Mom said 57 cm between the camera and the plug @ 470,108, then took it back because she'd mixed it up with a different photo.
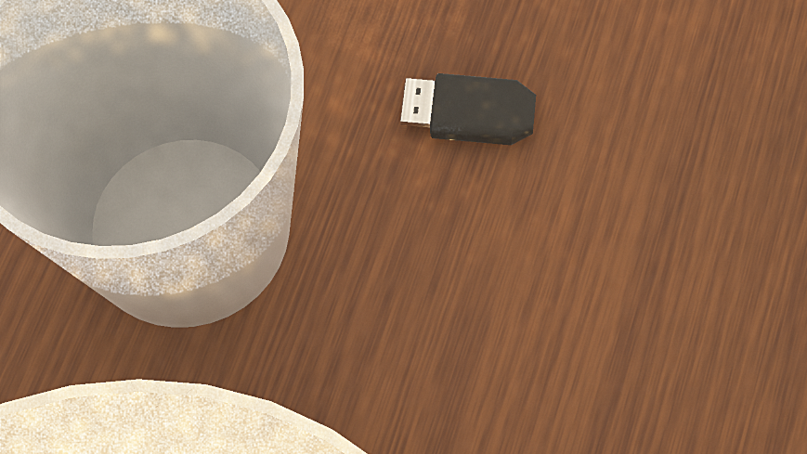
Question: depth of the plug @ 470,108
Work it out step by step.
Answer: True size ≈ 3.9 cm
Edges: (402, 102), (534, 114)
Apparent size = sqrt((534 - 402)^2 + (114 - 102)^2) = 133 px
Focal length ≈ 1580 px
Depth = focal length * true size / apparent size = 1580 * 3.9 / 133 = 46.3 cm
